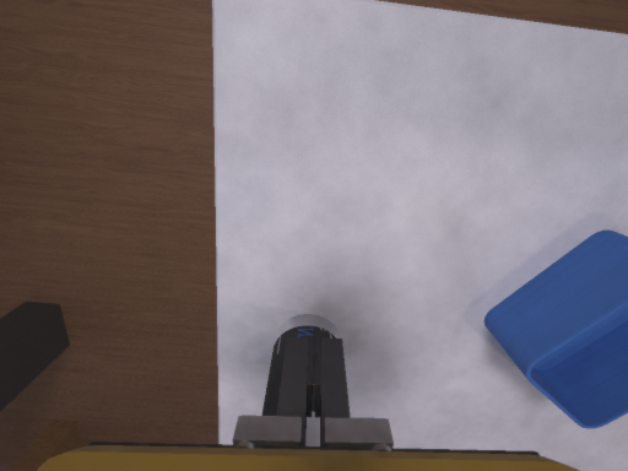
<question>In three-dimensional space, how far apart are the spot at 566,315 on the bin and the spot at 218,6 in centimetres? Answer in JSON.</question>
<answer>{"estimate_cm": 29.8}</answer>
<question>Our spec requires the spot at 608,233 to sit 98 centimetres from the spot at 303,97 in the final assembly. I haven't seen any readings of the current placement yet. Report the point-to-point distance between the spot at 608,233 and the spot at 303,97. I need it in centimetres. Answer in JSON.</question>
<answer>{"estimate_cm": 24.3}</answer>
